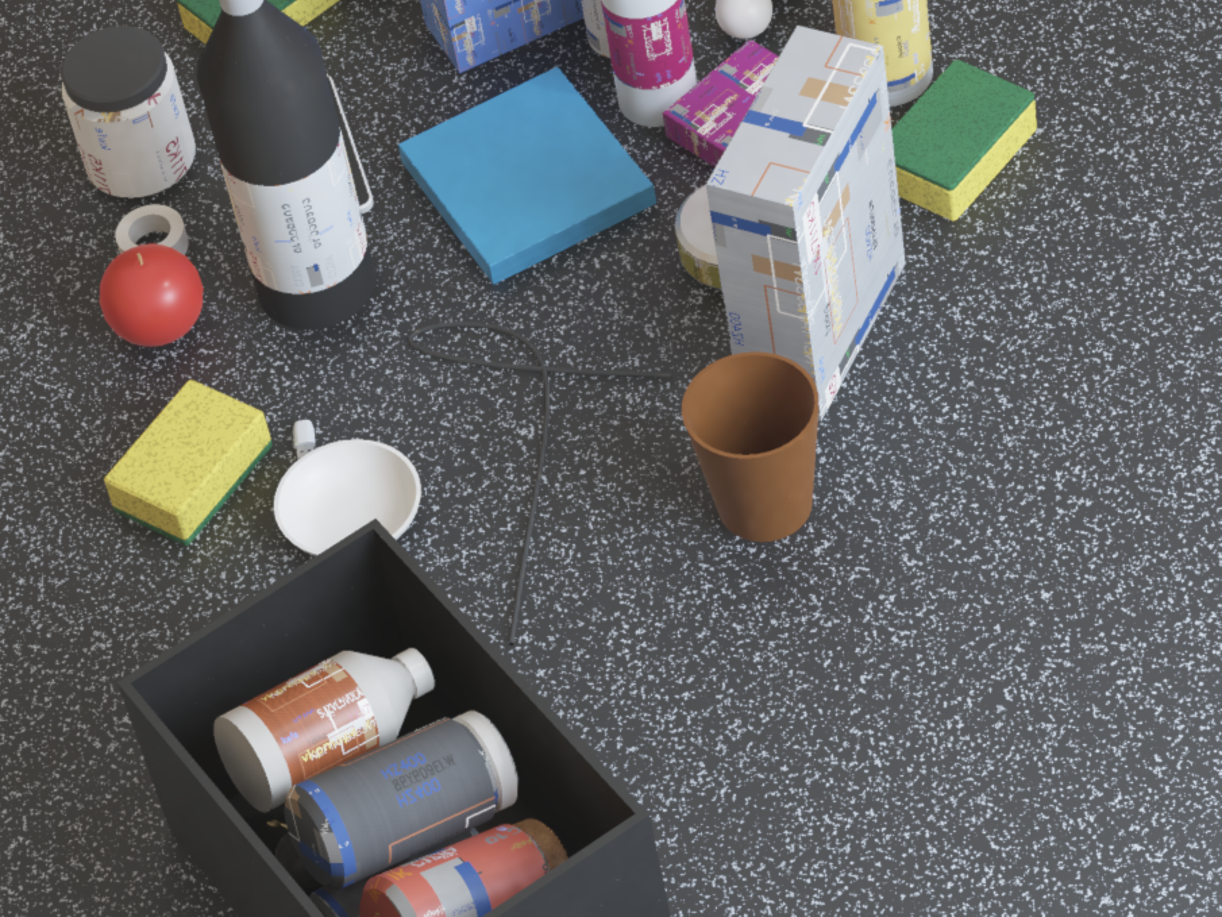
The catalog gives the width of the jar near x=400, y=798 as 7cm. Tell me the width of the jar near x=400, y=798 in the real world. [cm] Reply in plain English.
Based on your figure, 7cm.
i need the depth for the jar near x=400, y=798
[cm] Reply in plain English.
The depth is 265cm.
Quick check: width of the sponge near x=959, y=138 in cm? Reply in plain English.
8cm wide.
